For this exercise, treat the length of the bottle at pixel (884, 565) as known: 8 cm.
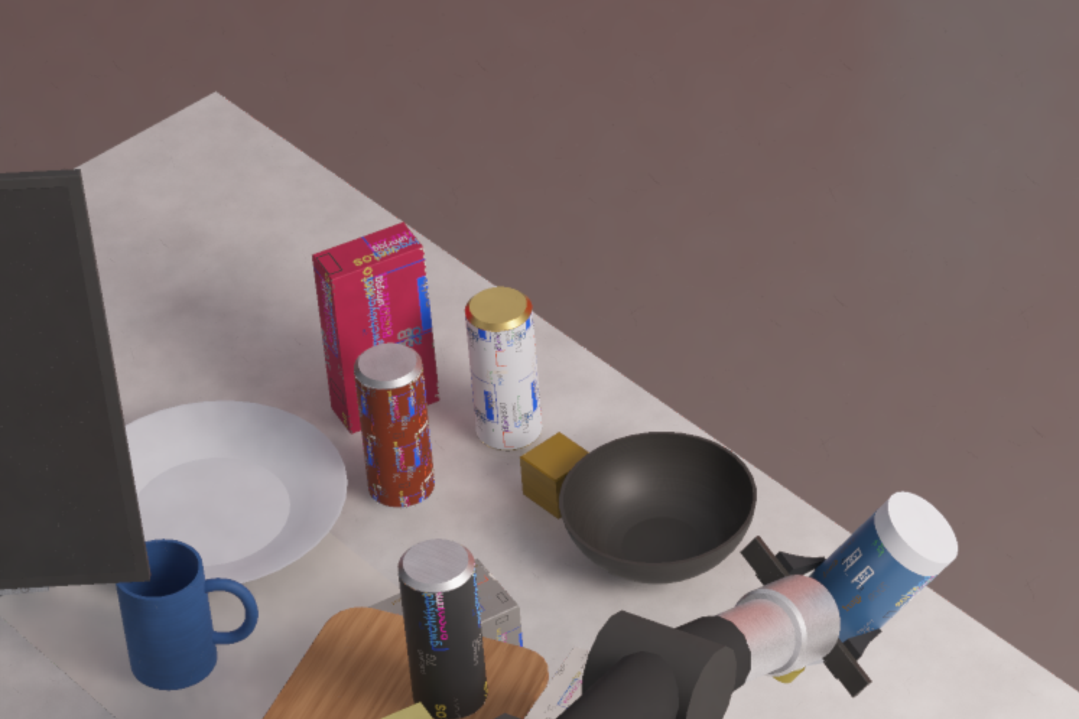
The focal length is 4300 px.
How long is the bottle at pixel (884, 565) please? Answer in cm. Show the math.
Real size ≈ 8.0 cm (your figure)
So the length is 8.0 cm.
